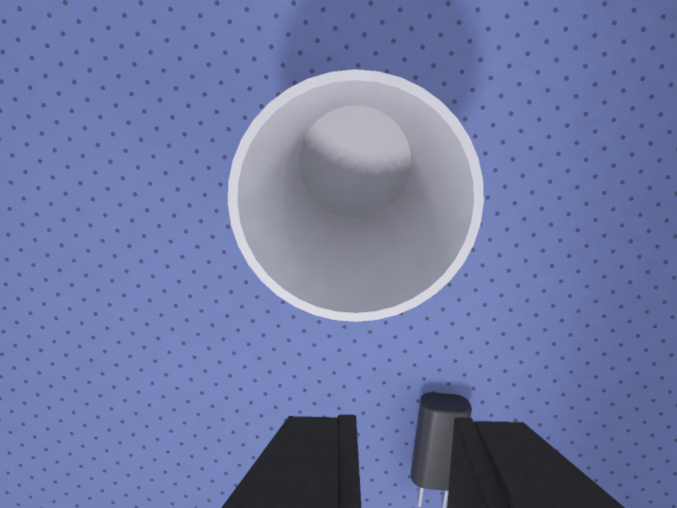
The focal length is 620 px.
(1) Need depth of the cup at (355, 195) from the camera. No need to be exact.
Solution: The cup at (355, 195) sits about 11in away.
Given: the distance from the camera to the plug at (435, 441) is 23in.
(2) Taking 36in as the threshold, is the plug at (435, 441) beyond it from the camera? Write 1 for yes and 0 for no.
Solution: 0
